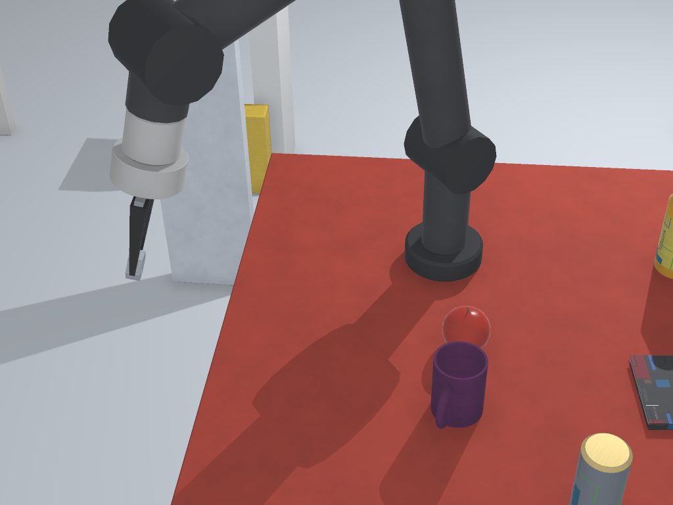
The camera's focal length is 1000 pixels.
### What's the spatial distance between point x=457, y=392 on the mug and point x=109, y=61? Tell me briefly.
Estimated: 96 inches.

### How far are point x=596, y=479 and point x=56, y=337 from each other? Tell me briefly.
61 inches or so.

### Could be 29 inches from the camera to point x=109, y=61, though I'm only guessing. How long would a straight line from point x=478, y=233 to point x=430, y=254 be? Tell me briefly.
roughly 4 inches

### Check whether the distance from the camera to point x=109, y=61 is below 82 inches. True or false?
false

